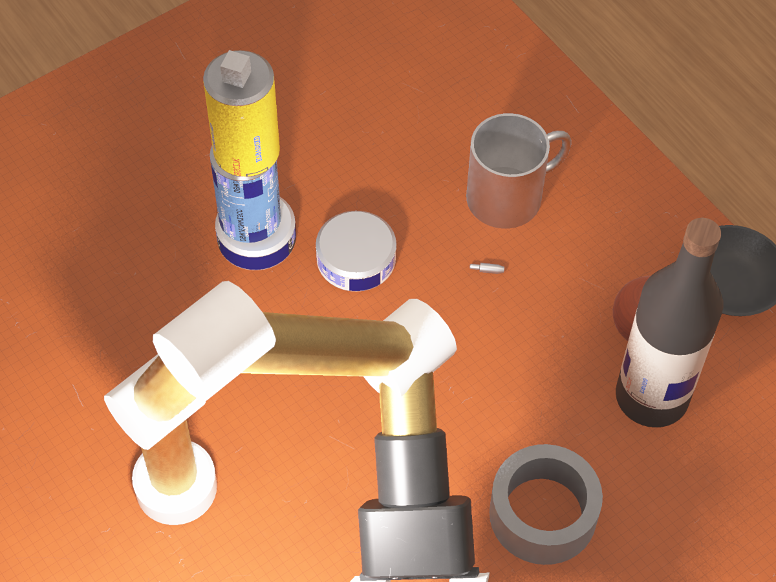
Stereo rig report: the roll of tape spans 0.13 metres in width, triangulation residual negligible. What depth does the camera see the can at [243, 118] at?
The camera is 1.92 metres from the can at [243, 118].
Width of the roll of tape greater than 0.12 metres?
yes
